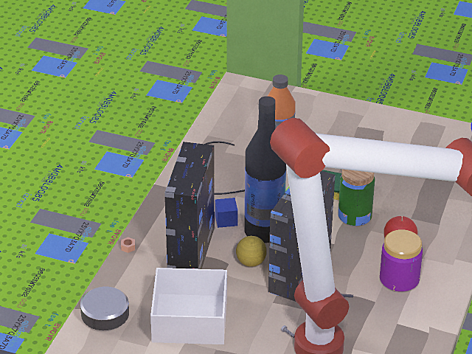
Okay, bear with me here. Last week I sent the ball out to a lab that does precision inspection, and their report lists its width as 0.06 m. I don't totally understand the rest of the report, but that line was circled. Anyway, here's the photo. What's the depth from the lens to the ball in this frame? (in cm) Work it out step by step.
True size ~ 6.0 cm (from the question)
Opposite edges: (236, 251), (266, 251)
Size in the image = 266 - 236 = 30 px
Focal length ~ 1480 px
Distance = focal length * true size / size in the image = 1480 * 6.0 / 30 = 296.0 cm
